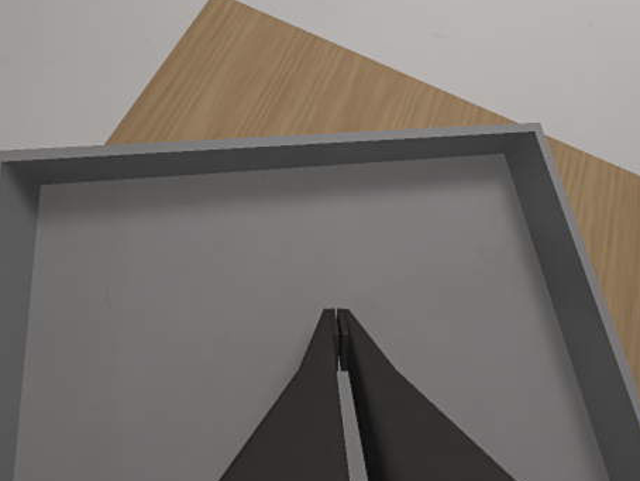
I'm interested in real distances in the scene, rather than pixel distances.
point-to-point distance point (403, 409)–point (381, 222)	9.7 cm
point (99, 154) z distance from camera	12.4 cm
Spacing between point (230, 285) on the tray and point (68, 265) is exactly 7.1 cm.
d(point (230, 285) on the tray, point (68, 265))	7.1 cm
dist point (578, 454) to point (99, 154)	25 cm
